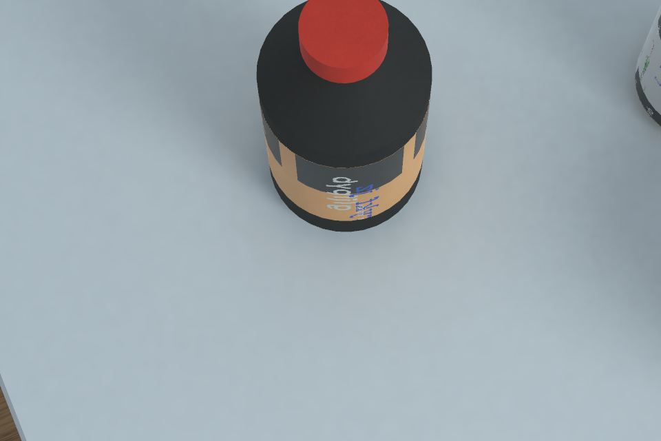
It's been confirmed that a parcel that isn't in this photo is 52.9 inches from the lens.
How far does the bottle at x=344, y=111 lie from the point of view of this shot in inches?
Approximately 21.7 inches
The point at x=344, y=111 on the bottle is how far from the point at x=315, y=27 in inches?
Approximately 1.3 inches
